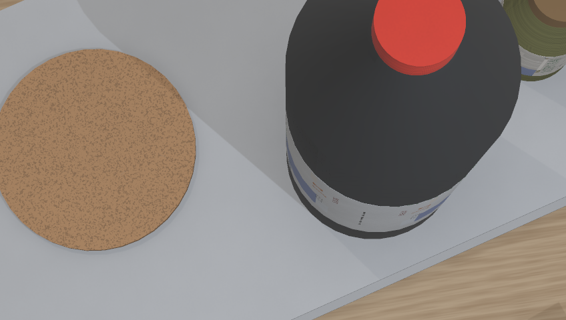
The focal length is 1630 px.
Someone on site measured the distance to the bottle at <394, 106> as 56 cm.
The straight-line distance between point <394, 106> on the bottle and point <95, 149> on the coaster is 29.9 cm.
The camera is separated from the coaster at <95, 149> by 82.8 cm.
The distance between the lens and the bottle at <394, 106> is 56 cm.
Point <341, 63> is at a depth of 56.7 cm.
